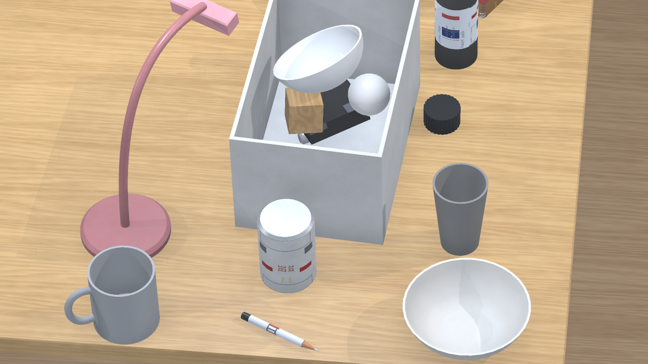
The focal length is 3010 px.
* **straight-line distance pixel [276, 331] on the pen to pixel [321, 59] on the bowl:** 0.41 m.
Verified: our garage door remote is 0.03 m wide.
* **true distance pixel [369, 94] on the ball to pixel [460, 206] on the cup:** 0.23 m.
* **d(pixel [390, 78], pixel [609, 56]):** 1.35 m.
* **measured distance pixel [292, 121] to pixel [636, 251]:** 1.27 m.
